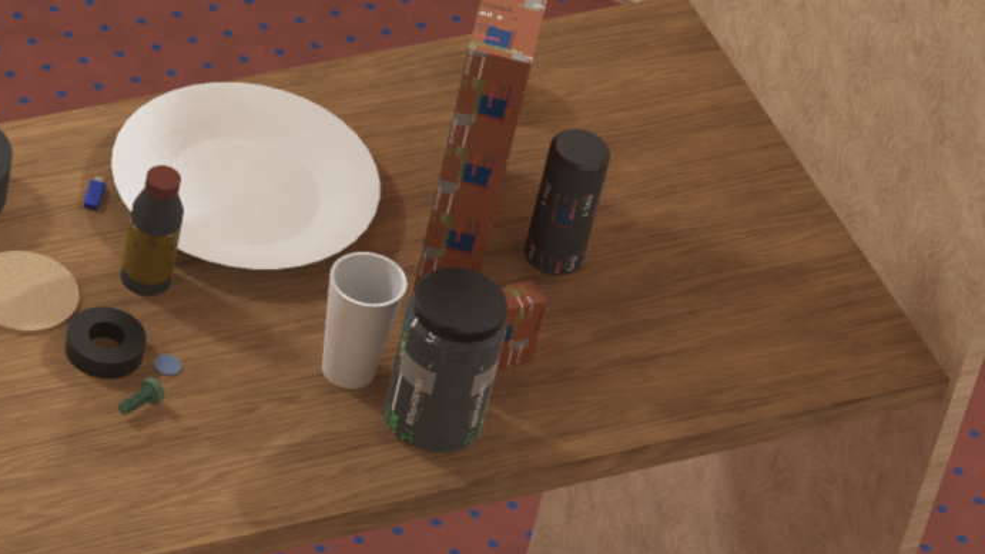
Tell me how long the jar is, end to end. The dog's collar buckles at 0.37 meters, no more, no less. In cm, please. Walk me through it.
Depth ≈ 437.9 cm
Edge pixels: (424, 448), (468, 269)
Apparent size = √((468 − 424)² + (448 − 269)²) = 184 px
Focal length ≈ 5210 px
True size = depth × apparent size ÷ focal length = 437.9 × 184 ÷ 5210 = 15.5 cm
